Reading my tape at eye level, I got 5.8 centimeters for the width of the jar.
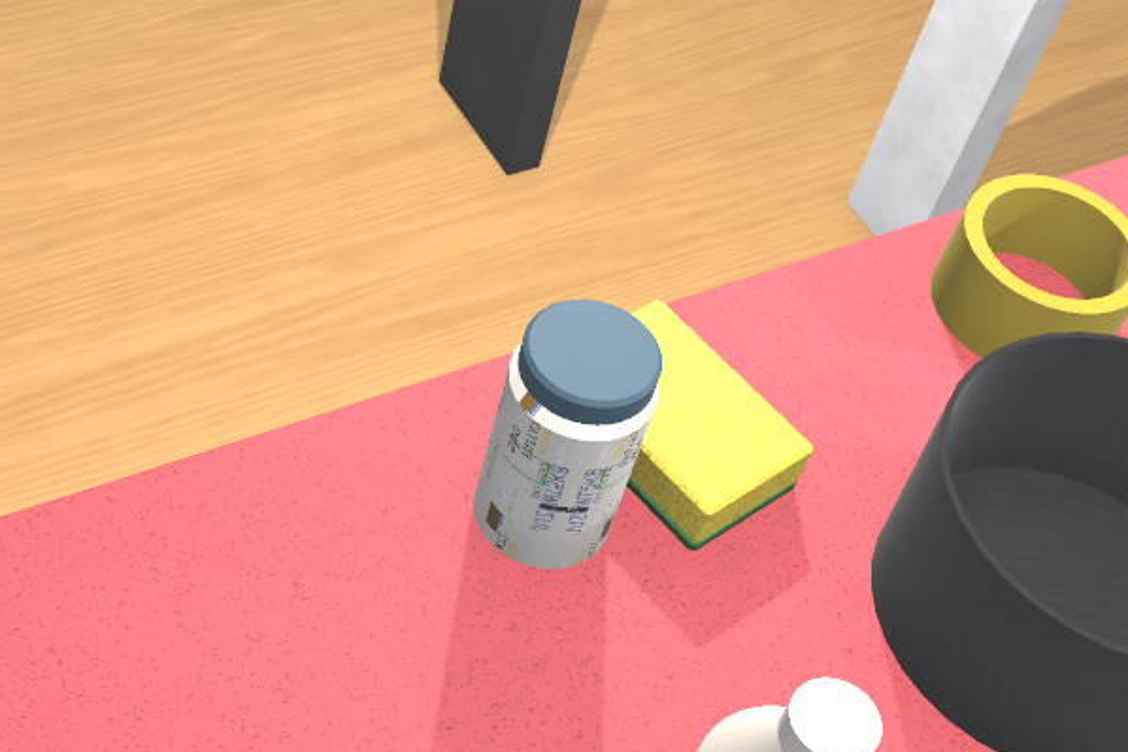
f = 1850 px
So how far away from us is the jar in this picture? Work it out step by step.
Actual span: about 5.8 cm (your figure)
Edge pixels: (498, 411), (635, 457)
Span in the image = sqrt((635 - 498)^2 + (457 - 411)^2) = 145 px
Distance from the camera = focal length * actual span / span in the image = 1850 * 5.8 / 145 = 74.0 cm
